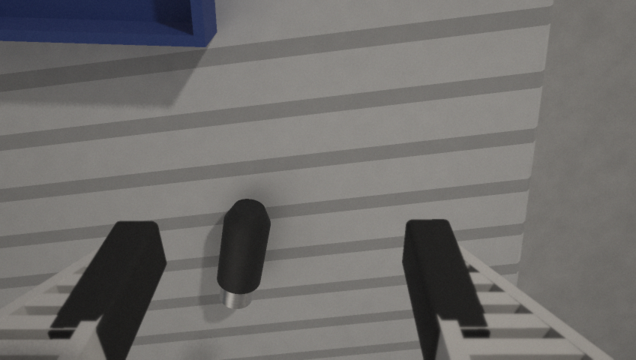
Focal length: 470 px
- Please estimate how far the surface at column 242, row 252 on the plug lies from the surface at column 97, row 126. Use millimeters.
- Around 77 mm, point to point.
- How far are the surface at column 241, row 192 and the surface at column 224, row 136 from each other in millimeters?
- My estimate is 27 mm.
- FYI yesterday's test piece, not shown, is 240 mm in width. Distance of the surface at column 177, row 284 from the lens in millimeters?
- About 230 mm from the camera.
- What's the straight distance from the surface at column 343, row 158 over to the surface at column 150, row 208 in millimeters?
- They're about 88 mm apart.
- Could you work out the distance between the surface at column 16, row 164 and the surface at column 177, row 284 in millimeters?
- About 89 mm apart.
